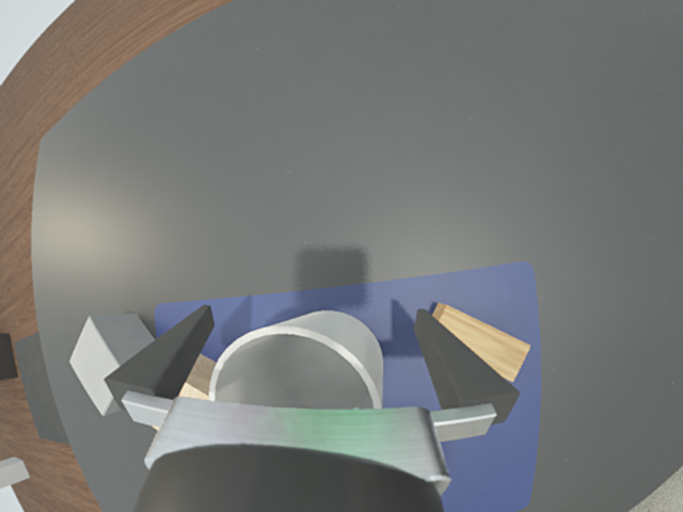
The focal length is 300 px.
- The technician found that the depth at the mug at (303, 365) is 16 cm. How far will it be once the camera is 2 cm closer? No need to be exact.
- 14 cm.
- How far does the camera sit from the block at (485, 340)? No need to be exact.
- 13 cm.
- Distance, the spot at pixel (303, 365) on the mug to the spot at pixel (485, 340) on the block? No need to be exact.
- 10 cm.
